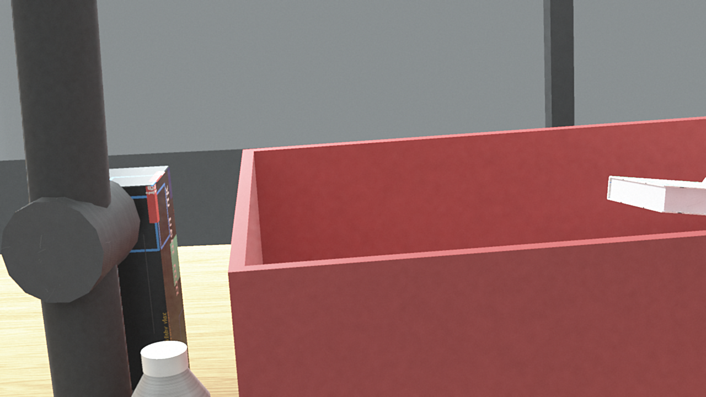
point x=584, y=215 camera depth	1132 millimetres
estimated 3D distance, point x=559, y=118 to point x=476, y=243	1883 millimetres
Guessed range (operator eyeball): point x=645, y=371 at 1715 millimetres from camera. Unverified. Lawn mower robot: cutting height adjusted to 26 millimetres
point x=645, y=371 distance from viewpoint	752 millimetres
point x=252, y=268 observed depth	719 millimetres
